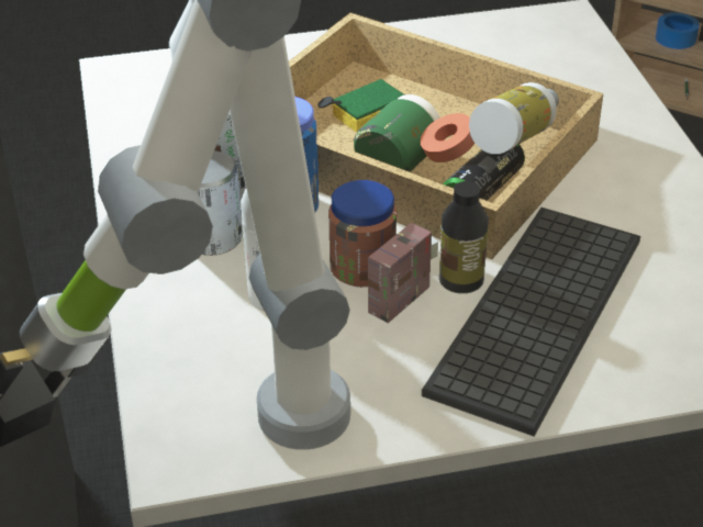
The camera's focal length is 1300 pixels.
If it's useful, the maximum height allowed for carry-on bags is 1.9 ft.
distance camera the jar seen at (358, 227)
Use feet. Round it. About 5 ft from the camera.
